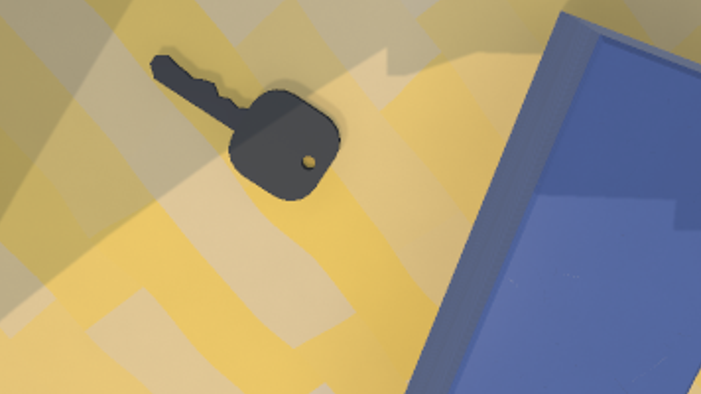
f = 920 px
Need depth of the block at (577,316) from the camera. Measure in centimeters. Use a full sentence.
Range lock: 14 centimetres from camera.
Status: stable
Measured from the camera, the block at (577,316) is 14 centimetres away.

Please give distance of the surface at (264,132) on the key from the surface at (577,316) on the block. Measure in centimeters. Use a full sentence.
Measured point to point, the surface at (264,132) on the key and the surface at (577,316) on the block are 7.8 centimetres apart.

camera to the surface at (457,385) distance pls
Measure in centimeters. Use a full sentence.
In camera coordinates, the surface at (457,385) has a depth of 14.5 centimetres.

